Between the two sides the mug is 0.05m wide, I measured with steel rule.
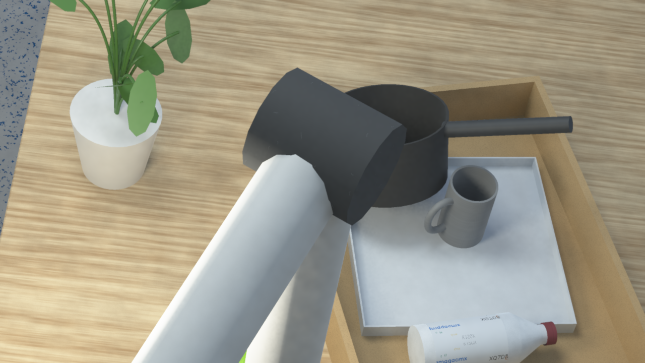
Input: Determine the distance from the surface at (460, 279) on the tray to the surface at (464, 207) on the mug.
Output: 0.08m.
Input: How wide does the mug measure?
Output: 0.05m.
